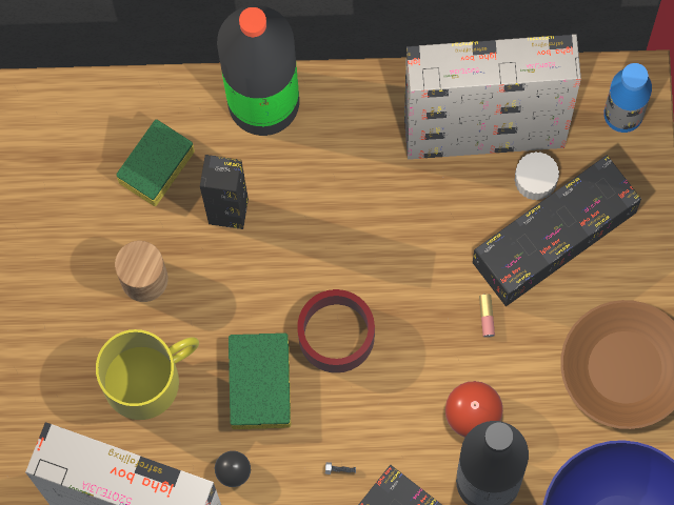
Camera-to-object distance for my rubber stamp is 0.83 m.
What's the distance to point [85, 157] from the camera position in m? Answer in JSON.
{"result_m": 3.4}
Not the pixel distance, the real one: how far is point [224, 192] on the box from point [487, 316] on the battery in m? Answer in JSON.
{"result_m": 0.36}
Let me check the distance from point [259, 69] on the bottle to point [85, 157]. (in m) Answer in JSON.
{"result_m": 0.33}
